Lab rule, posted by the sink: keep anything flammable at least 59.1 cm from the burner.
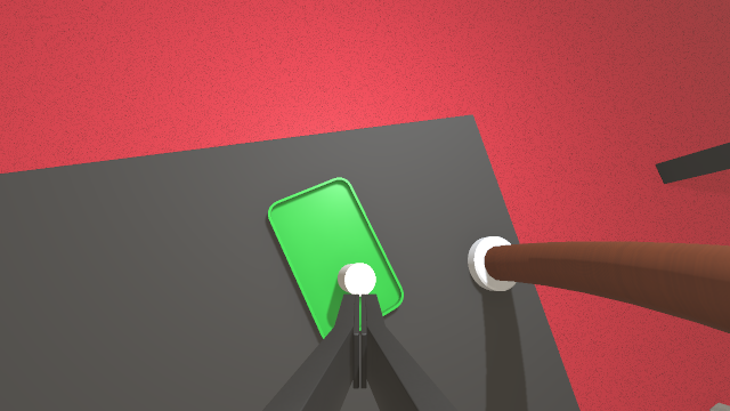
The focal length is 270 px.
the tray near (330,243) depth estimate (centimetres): 39.6
